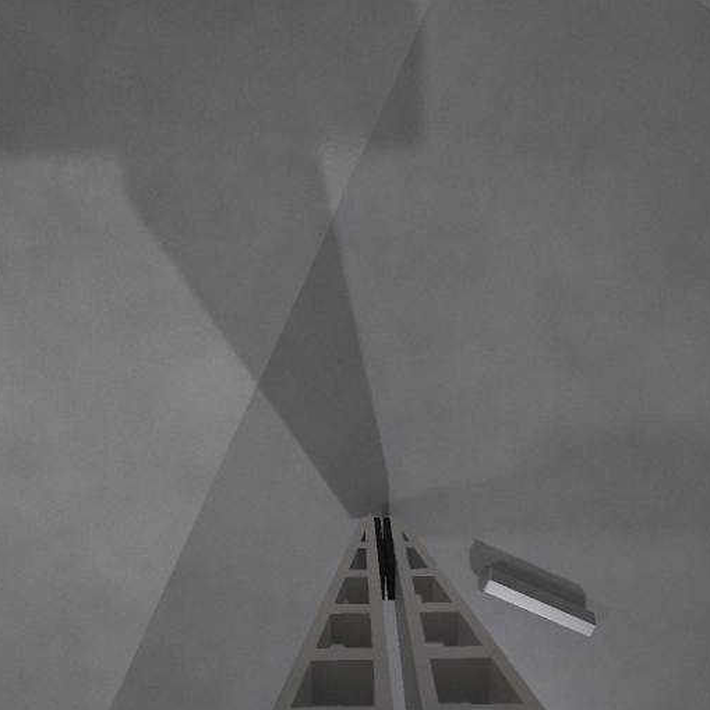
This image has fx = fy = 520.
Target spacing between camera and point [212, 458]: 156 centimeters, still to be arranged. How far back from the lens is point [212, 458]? 18 centimeters
